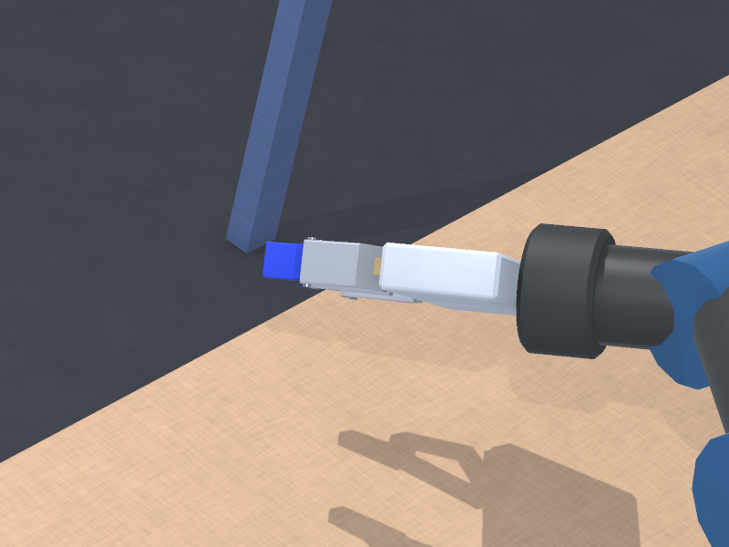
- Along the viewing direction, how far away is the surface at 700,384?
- Roughly 1.6 m.
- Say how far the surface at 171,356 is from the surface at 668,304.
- 1.6 m
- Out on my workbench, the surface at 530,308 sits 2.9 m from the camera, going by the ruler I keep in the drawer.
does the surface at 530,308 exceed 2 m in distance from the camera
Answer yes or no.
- yes
